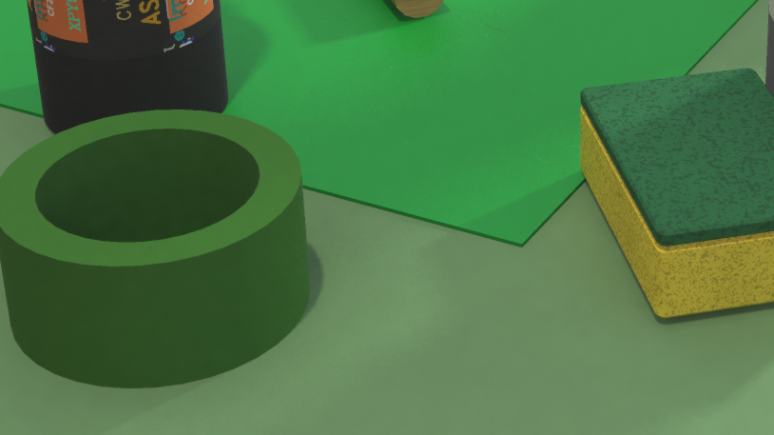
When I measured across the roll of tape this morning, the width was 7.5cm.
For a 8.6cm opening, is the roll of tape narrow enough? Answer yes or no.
yes

